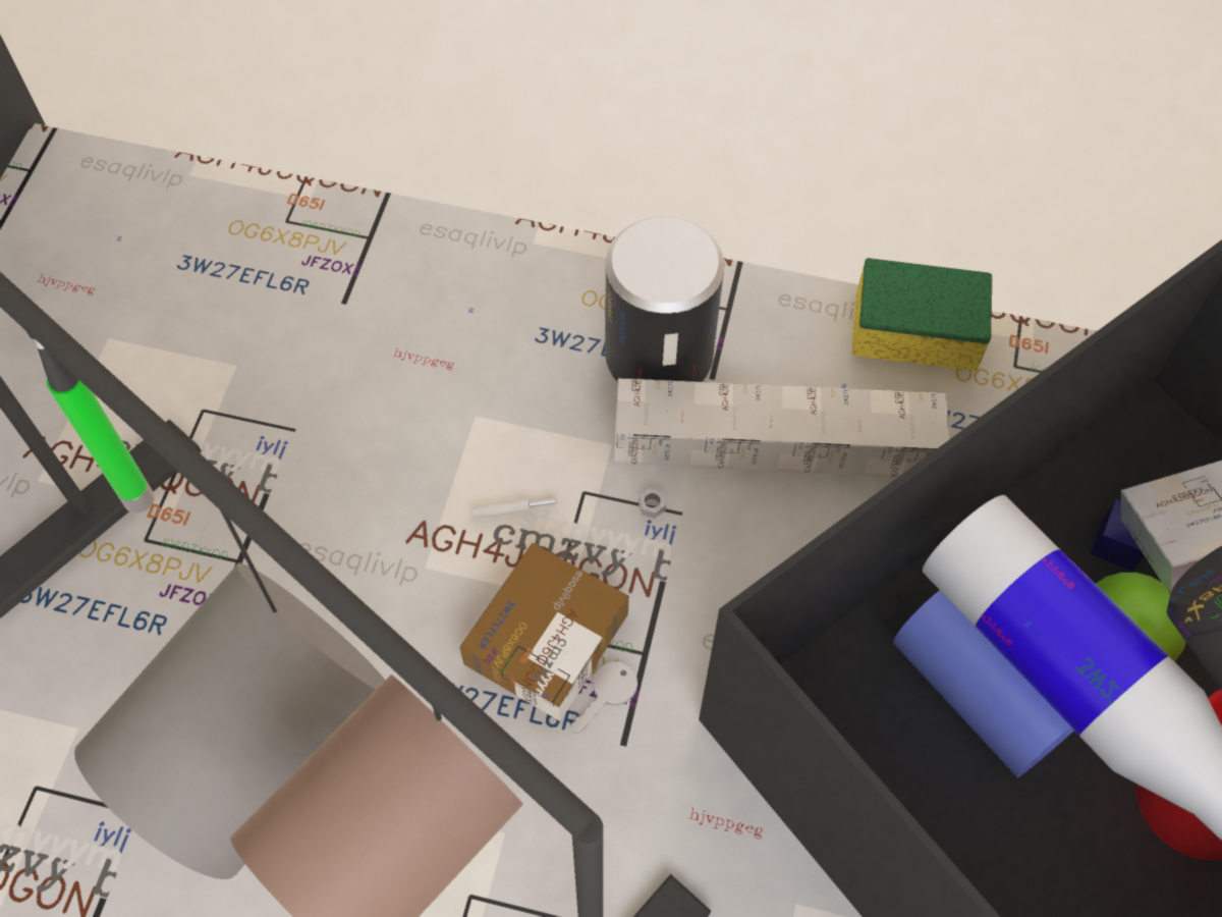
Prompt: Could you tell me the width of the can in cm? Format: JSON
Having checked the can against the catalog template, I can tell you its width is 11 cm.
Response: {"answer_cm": 11}

